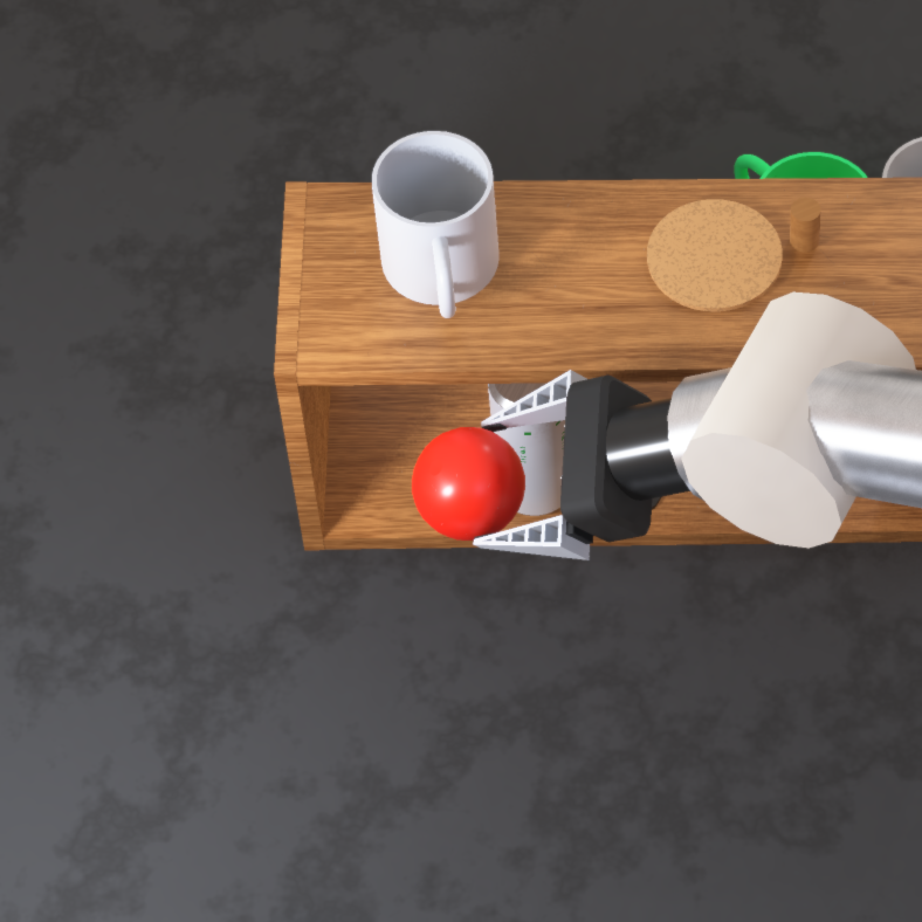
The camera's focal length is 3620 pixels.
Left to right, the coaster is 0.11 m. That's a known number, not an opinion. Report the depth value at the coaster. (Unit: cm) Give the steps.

Actual size: about 11.0 cm (your figure)
Endpoints: (647, 255), (782, 255)
Apparent size = 782 - 647 = 135 px
Depth = focal length * actual size / apparent size = 3620 * 11.0 / 135 = 295.0 cm
